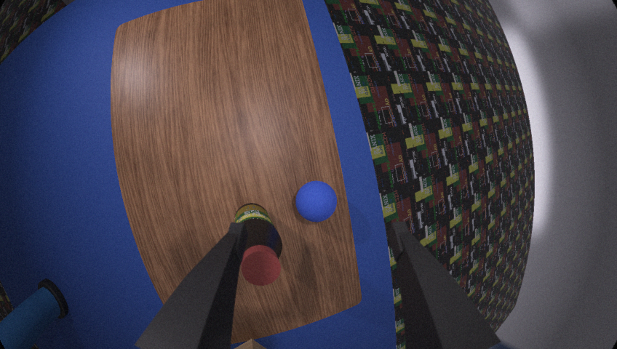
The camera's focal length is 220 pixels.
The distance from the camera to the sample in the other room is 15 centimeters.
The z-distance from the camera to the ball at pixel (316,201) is 26.9 centimeters.
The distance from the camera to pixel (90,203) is 21.9 centimeters.
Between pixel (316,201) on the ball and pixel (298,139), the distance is 10 centimeters.
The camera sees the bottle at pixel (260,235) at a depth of 17.9 centimeters.
